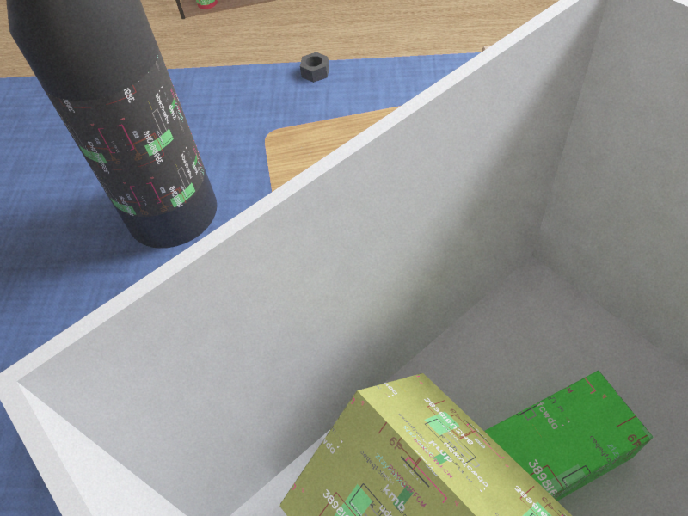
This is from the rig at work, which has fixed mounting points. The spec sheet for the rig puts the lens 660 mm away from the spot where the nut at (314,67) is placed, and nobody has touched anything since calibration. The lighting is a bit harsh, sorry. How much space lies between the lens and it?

660 mm.

